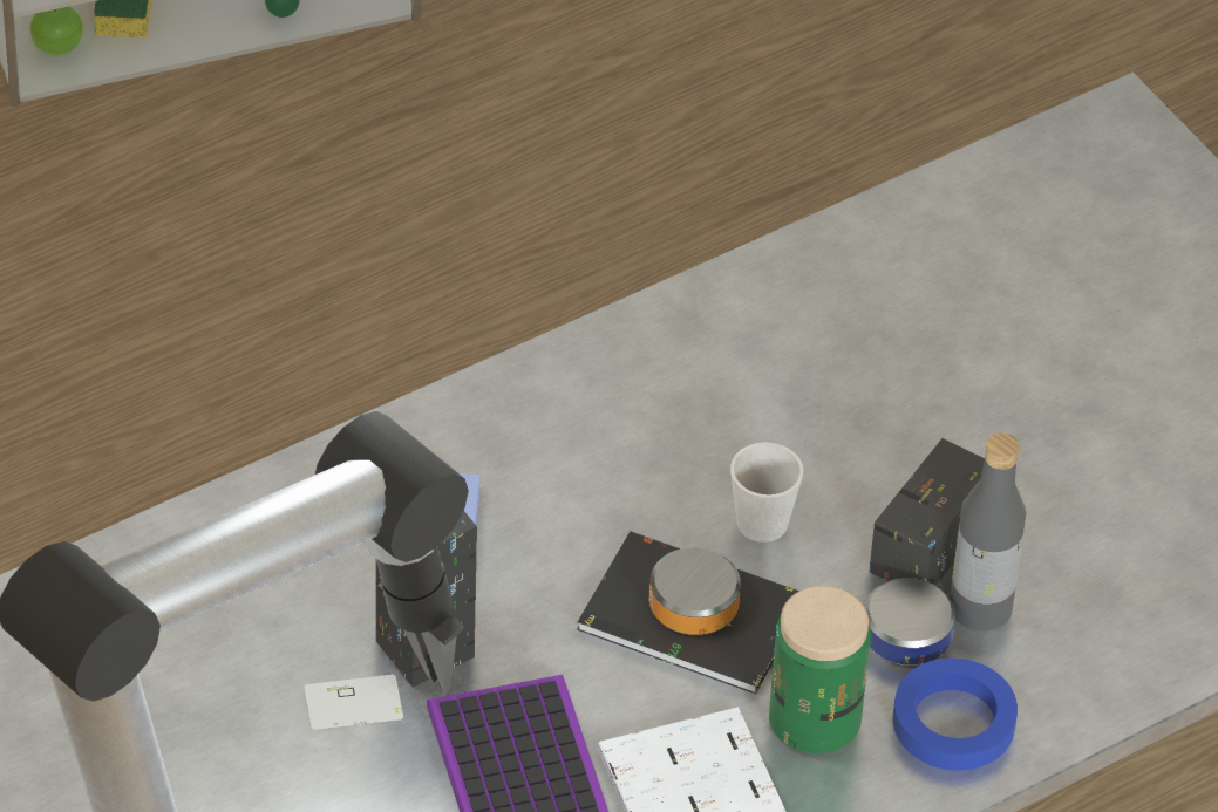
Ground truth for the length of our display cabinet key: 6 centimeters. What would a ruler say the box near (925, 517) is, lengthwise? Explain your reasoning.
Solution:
Distance ≈ 495.5 cm
Opposite edges: (903, 577), (946, 441)
Span in pixels = √((946 − 903)² + (577 − 441)²) = 143 px
Focal length ≈ 5230 px
Physical span = distance × span in pixels ÷ focal length = 495.5 × 143 ÷ 5230 = 13.5 cm
